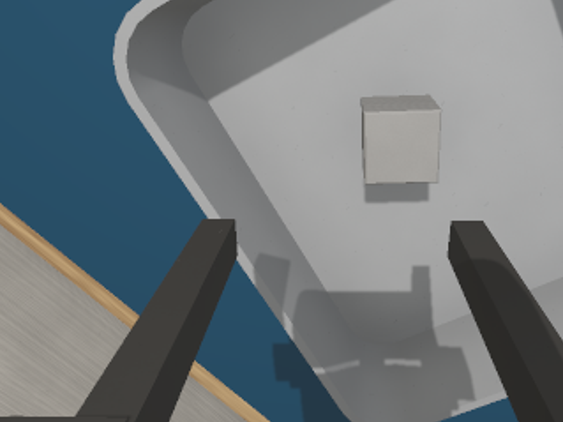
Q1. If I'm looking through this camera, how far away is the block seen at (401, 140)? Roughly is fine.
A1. Around 21 cm.

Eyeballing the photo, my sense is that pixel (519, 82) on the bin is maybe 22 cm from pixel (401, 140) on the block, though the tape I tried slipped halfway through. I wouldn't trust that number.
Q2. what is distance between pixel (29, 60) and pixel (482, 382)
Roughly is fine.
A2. Around 29 cm.

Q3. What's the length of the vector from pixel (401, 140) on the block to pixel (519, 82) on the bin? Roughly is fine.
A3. Around 8 cm.

